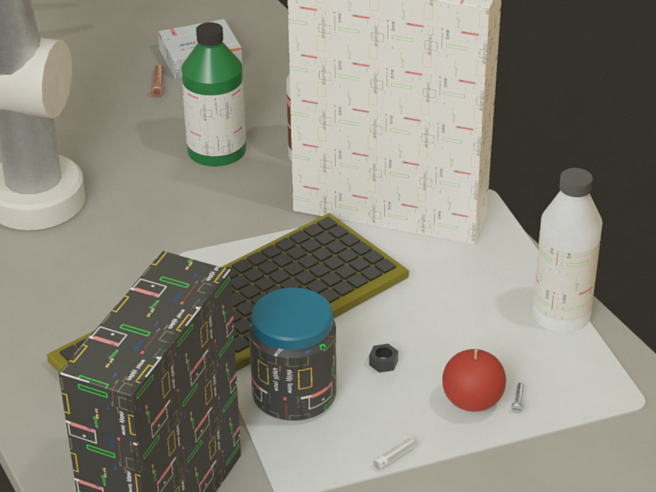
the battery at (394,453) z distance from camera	1.44 m.
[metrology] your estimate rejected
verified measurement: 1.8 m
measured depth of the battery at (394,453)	1.8 m.
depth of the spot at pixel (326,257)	2.07 m.
